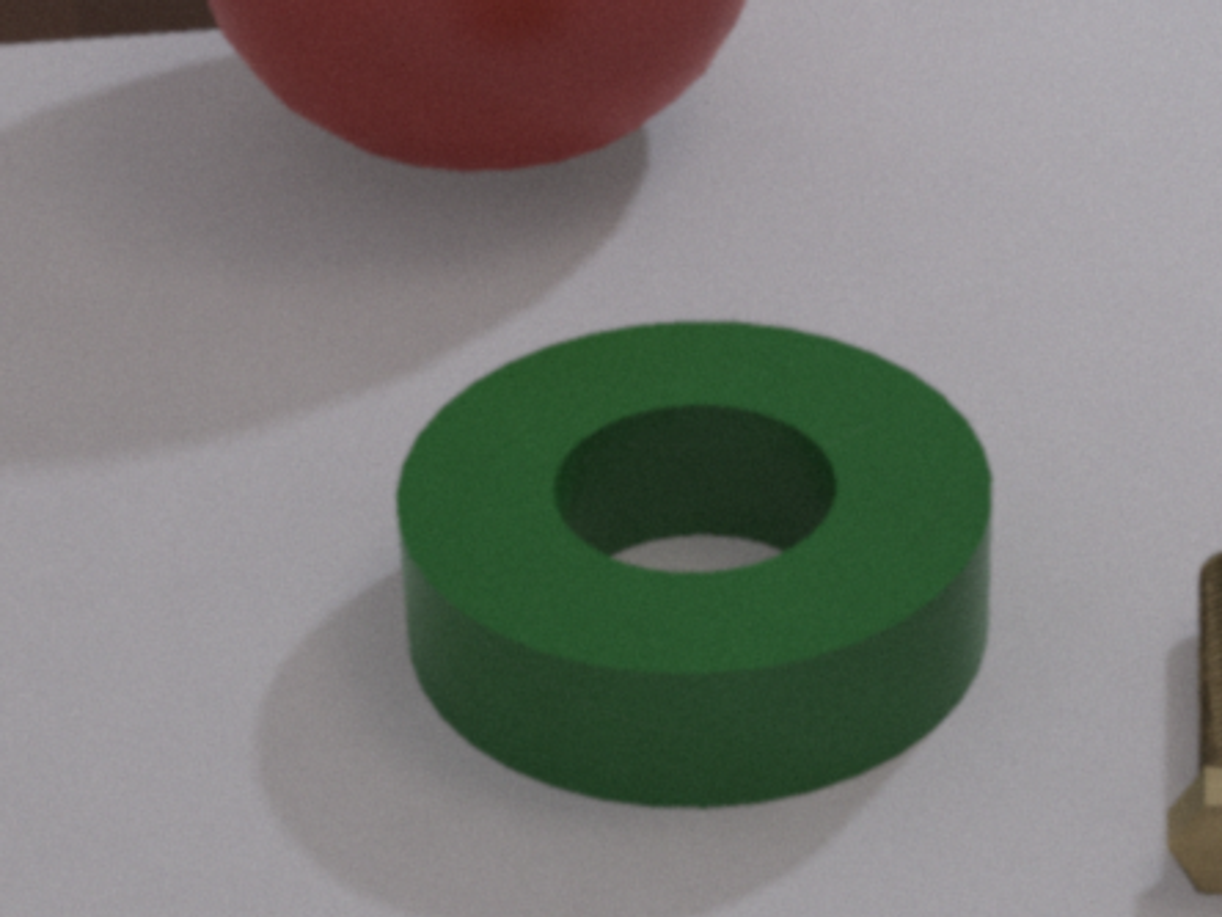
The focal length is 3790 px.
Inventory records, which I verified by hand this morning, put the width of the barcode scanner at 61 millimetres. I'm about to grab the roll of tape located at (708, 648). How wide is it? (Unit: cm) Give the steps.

Depth ≈ 41.8 cm
Endpoints: (403, 564), (989, 564)
Size in the image = 989 - 403 = 586 px
Real size = depth · size in the image / focal length = 41.8 · 586 / 3790 = 6.5 cm
